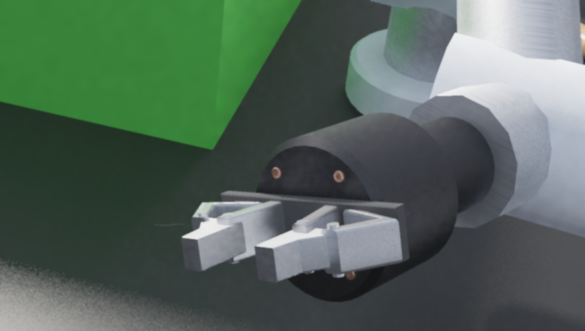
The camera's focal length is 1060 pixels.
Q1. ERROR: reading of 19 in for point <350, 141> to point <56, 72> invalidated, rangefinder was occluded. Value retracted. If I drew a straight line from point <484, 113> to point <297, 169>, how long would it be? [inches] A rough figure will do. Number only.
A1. 5

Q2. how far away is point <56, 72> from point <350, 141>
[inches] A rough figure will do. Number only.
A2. 14

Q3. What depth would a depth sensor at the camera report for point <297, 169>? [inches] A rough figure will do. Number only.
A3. 18

